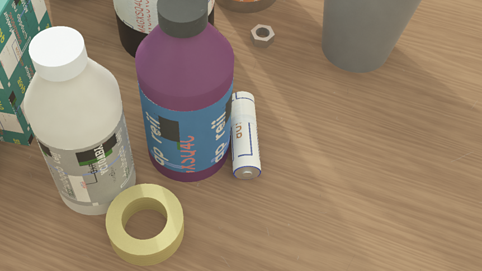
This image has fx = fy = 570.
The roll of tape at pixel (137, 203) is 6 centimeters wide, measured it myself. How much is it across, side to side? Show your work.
Physical size ≈ 6.0 cm, as given
Answer: 6.0 cm
